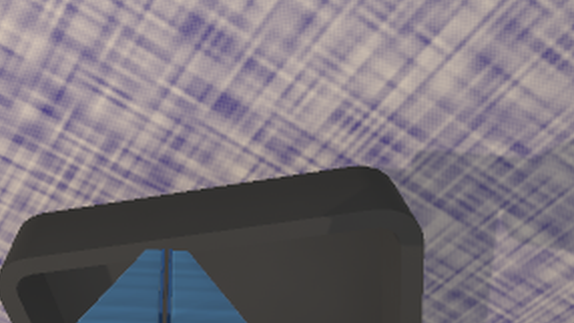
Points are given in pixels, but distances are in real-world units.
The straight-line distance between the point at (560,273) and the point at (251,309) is 11.5 cm.
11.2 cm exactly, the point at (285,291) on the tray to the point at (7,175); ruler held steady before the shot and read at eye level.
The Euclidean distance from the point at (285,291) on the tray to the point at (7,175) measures 11.2 cm.
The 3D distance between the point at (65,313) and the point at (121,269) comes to 3.4 cm.
